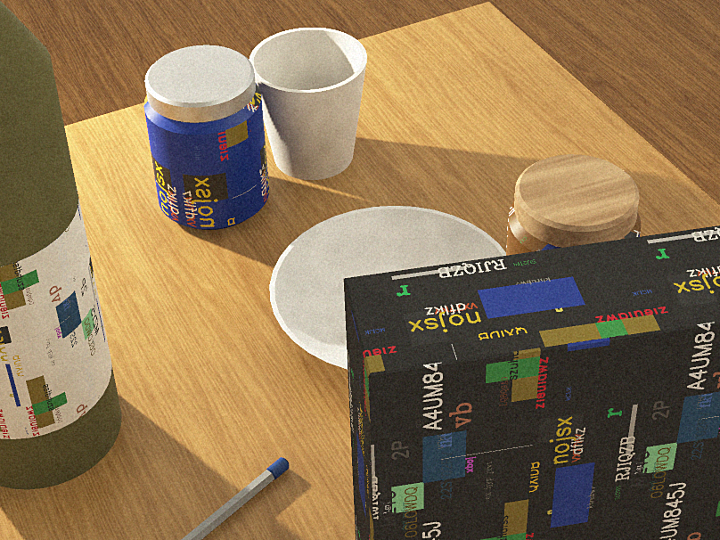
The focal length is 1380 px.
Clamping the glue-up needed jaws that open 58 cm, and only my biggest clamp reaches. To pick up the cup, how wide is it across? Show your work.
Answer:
Depth: about 89.0 cm
Edge pixels: (263, 114), (362, 91)
Span in the image = sqrt((362 - 263)^2 + (114 - 91)^2) = 102 px
Real span = depth * span in the image / focal length = 89.0 * 102 / 1380 = 6.6 cm
